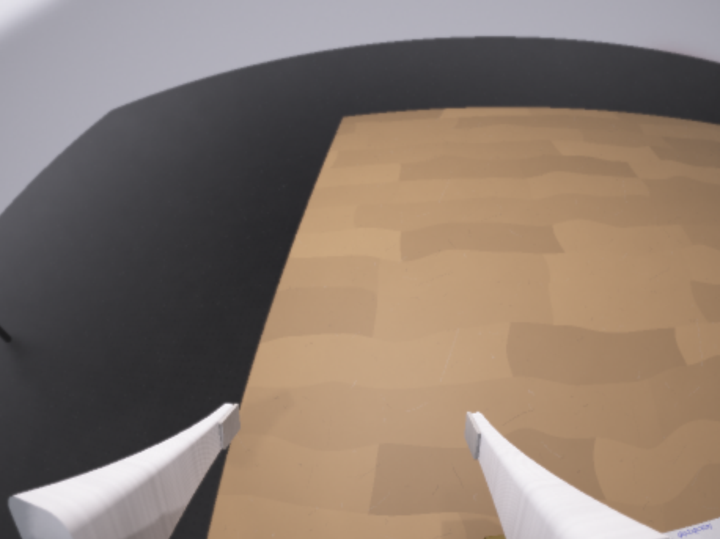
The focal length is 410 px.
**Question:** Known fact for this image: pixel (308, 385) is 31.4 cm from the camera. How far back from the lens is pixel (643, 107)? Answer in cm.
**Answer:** 202.2

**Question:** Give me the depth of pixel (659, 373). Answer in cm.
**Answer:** 25.5

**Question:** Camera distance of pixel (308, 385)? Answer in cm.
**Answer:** 31.4

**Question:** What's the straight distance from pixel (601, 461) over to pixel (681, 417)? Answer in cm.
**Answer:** 8.1

